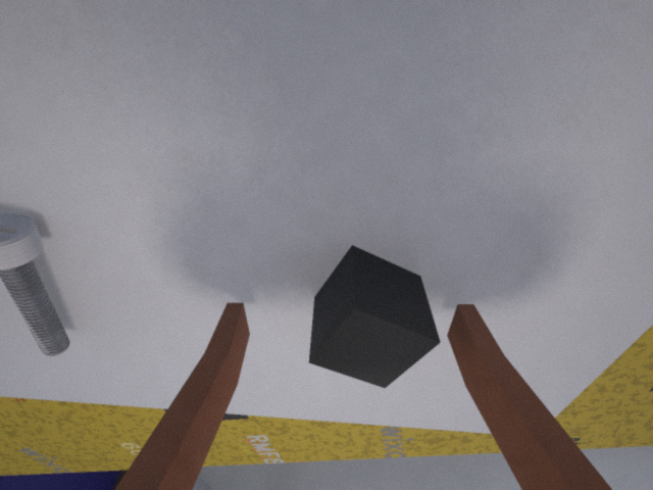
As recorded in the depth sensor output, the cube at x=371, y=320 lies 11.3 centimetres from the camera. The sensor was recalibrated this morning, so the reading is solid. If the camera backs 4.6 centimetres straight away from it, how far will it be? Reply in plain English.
That would be 15.9 centimetres.
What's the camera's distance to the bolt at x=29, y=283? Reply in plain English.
The z-distance from the camera to the bolt at x=29, y=283 is 14 centimetres.
